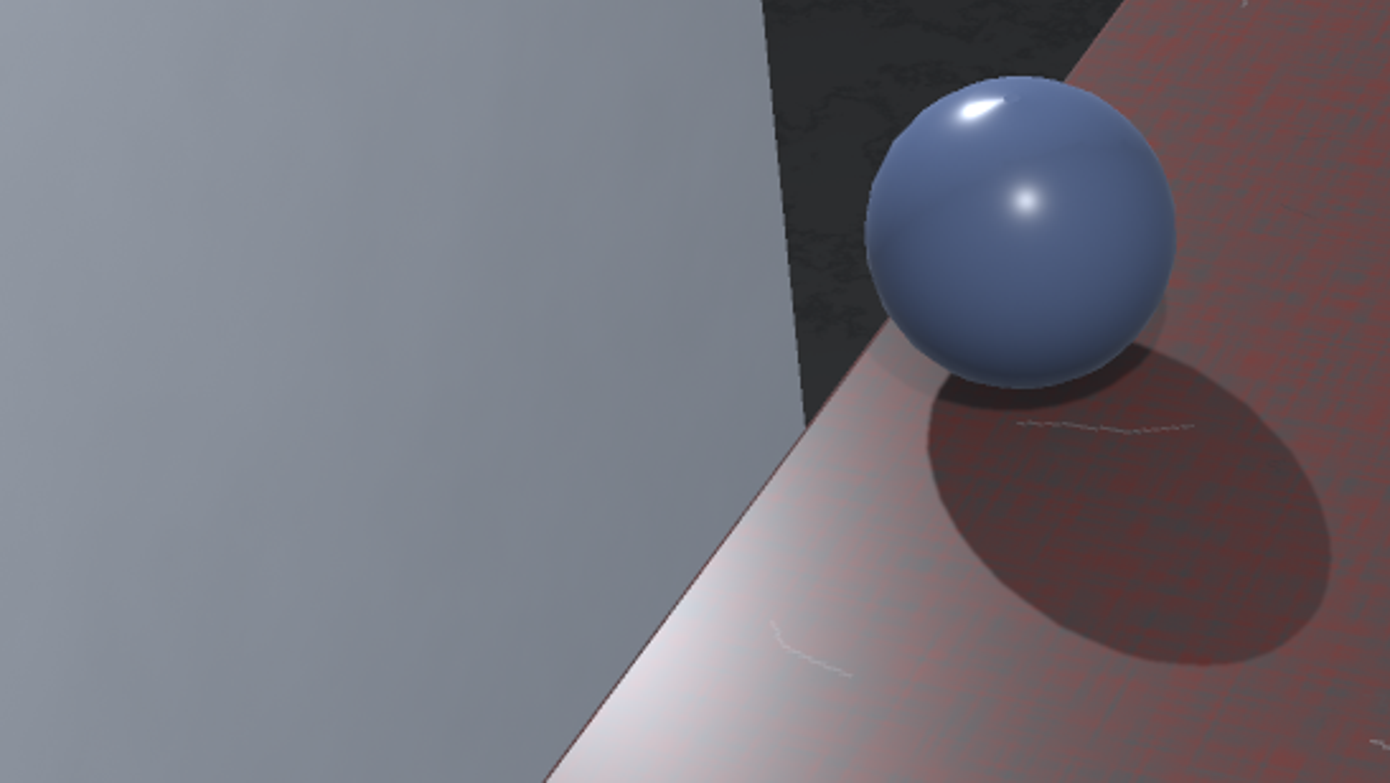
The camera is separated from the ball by 72cm.
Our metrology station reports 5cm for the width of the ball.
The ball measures 5cm across.
